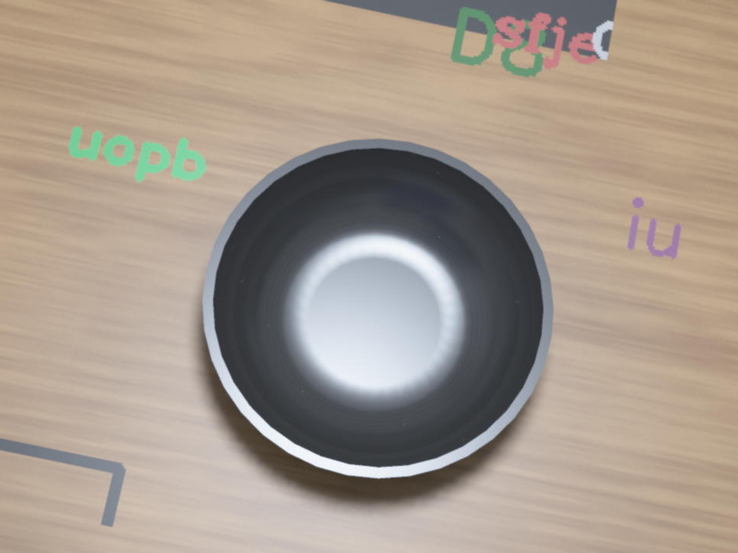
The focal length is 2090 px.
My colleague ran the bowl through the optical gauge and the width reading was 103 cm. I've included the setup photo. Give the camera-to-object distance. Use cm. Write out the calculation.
103 cm can't be right, so I'll go by the picture.
Physical size ≈ 10.3 cm
Opposite edges: (209, 259), (546, 356)
Size in pixels = √((546 − 209)² + (356 − 259)²) = 351 px
Distance = focal length × physical size / size in pixels = 2090 × 10.3 / 351 = 61.3 cm
